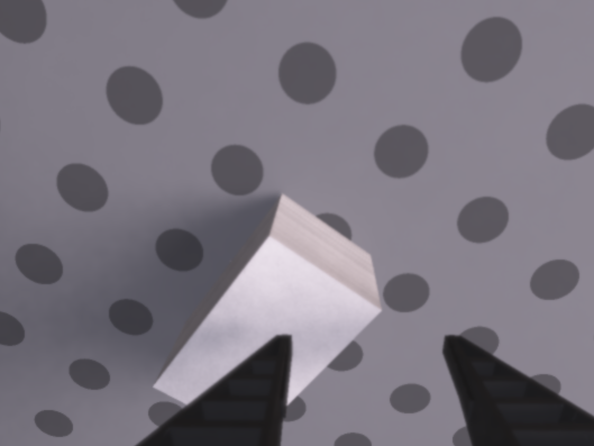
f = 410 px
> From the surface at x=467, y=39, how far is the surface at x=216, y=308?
approx 4 inches
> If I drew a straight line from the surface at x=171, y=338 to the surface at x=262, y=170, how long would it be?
It comes to 3.1 inches.
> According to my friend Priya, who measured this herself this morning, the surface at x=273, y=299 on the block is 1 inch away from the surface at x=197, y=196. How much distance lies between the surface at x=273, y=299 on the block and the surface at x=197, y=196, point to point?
1 inch, going by the figure you gave.
